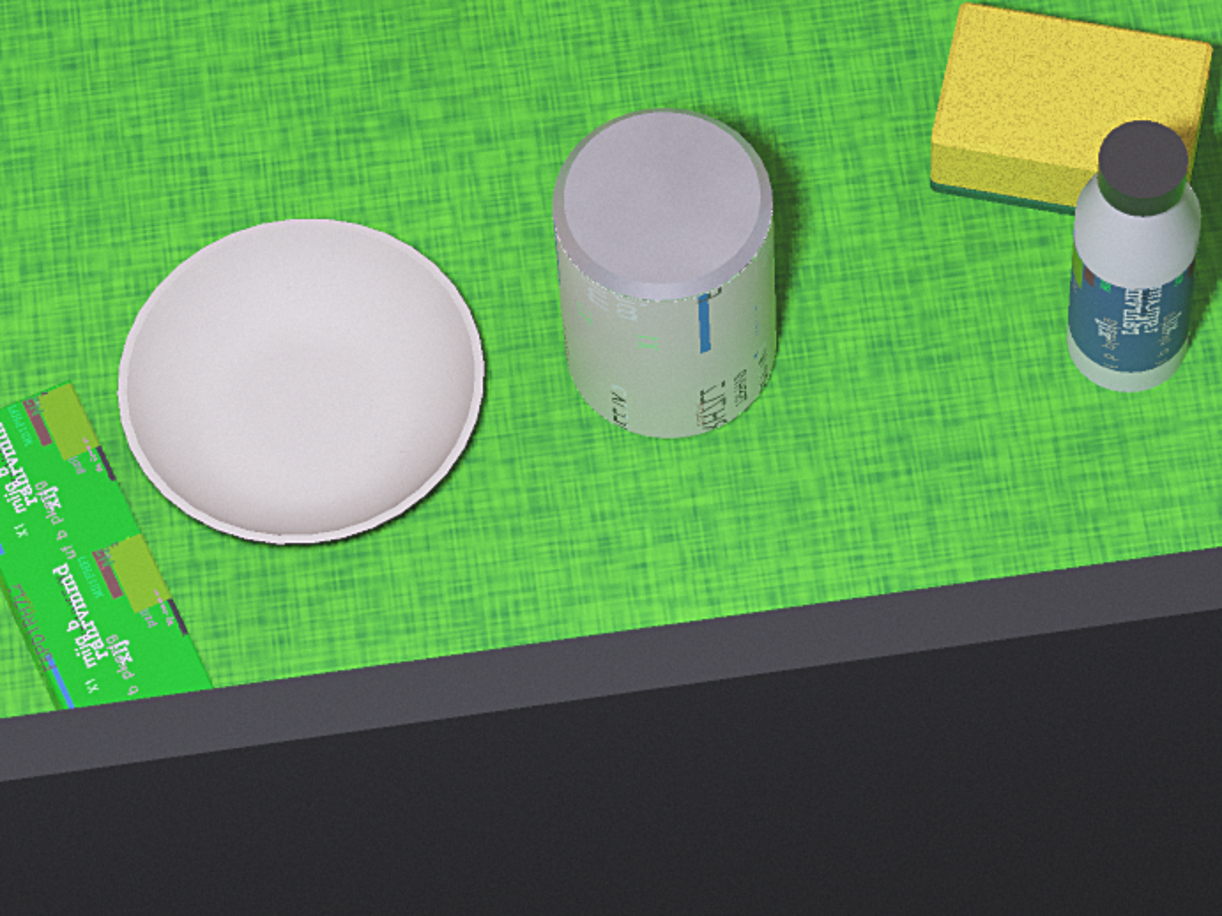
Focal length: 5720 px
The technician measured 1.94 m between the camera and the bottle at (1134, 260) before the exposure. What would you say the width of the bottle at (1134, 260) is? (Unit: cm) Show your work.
Distance from the camera ≈ 194.0 cm (from the question)
Edges: (1072, 251), (1195, 260)
Span in the image = √((1195 - 1072)² + (260 - 251)²) = 123 px
Physical span = distance from the camera × span in the image / focal length = 194.0 × 123 / 5720 = 4.2 cm
